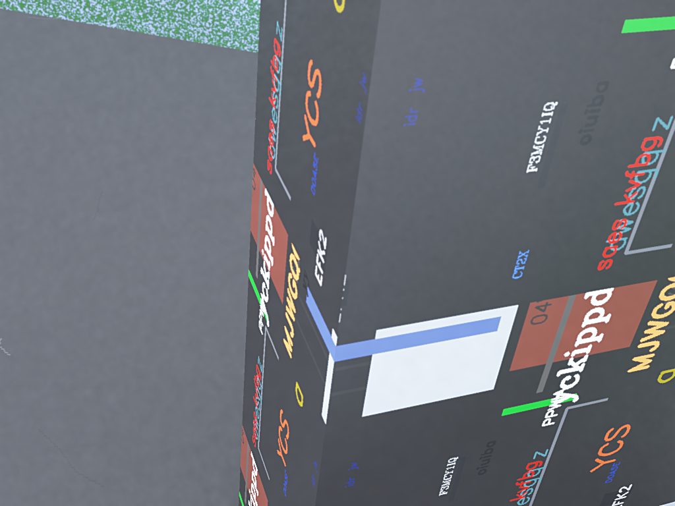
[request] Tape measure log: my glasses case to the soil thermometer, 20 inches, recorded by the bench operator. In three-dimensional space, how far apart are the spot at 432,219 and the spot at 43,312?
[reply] Roughly 11 inches.
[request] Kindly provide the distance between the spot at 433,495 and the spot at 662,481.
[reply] My estimate is 3.1 inches.
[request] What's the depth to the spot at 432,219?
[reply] I'd estimate 6.4 inches.
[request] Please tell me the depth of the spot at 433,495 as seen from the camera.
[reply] Roughly 8.8 inches.
